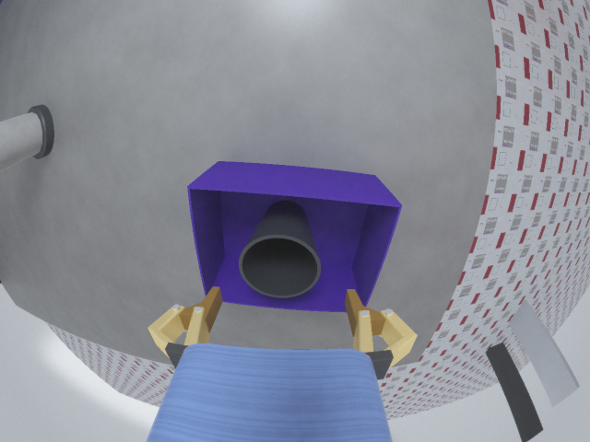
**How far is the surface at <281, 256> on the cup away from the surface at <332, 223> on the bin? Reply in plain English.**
Roughly 71 mm in a straight line.

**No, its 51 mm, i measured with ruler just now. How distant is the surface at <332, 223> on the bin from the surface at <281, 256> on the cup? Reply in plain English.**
51 mm

